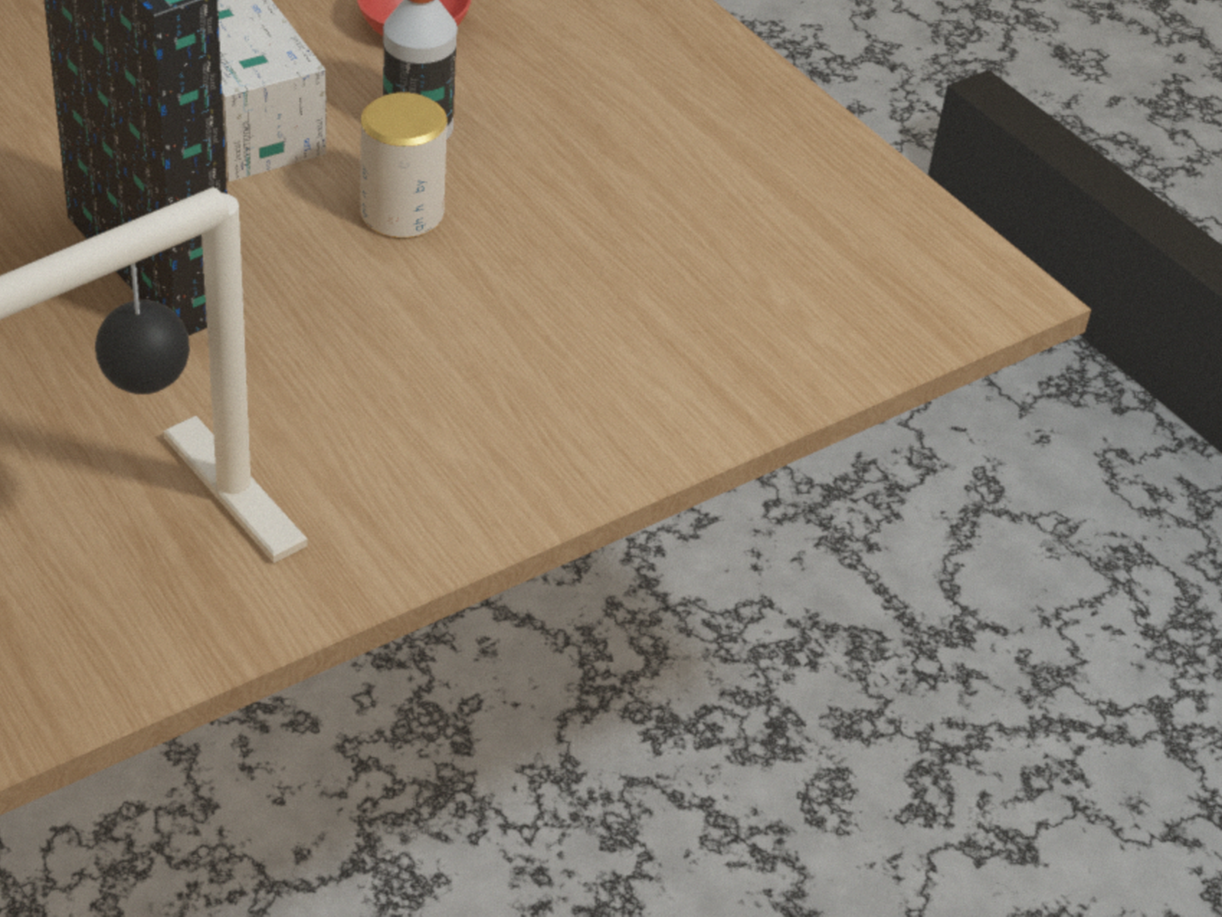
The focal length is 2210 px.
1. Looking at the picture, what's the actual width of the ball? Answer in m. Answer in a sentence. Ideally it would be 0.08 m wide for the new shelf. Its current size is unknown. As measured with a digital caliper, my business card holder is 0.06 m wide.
The ball has a width of 0.06 m.
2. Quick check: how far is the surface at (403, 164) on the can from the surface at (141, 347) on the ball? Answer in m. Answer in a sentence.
From the surface at (403, 164) on the can to the surface at (141, 347) on the ball it is 0.43 m.
